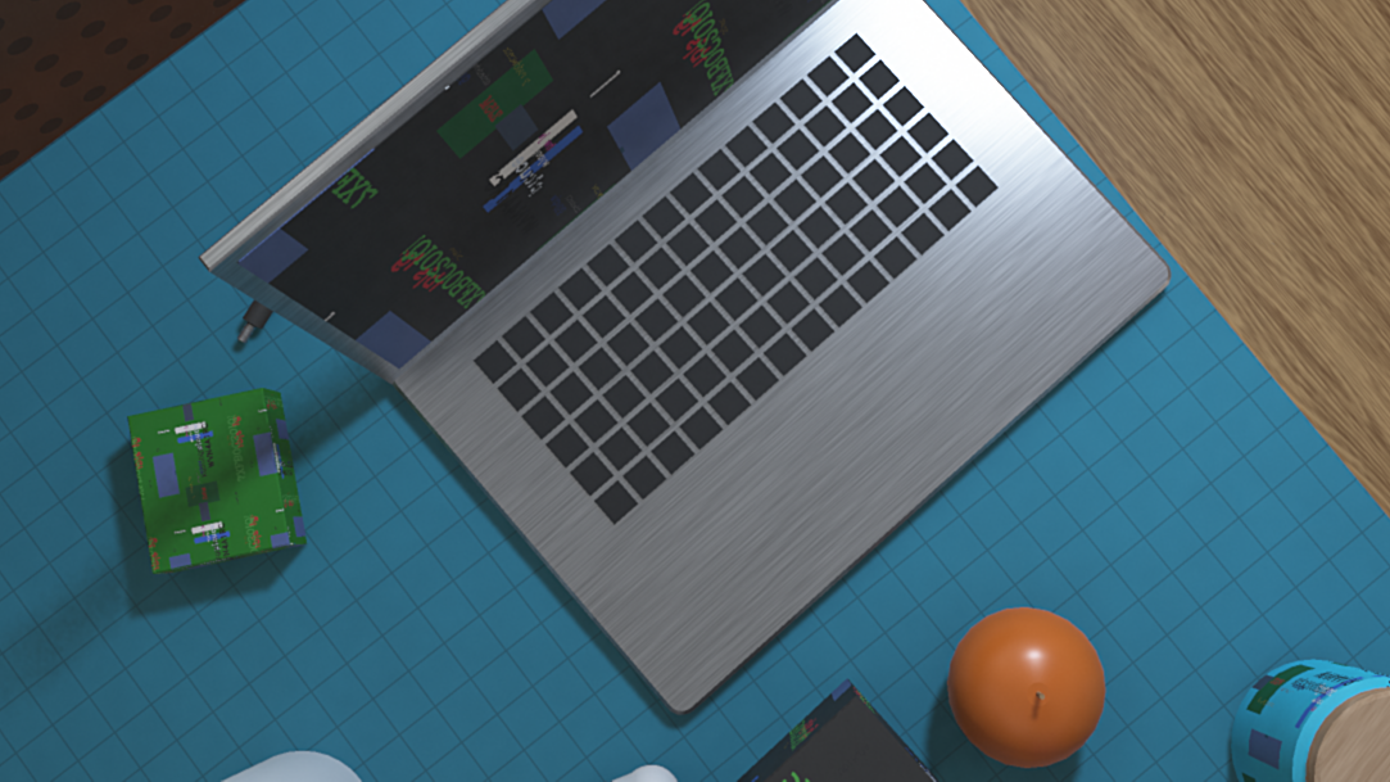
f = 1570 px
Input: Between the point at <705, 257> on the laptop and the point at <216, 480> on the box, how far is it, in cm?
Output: 26.7 centimeters
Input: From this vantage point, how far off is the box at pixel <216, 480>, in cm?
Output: 77.6 centimeters
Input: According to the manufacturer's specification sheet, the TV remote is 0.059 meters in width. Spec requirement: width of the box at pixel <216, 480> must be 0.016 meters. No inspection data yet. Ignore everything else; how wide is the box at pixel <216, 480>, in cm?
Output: 7.4 centimeters
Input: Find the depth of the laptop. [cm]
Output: 80.9 centimeters
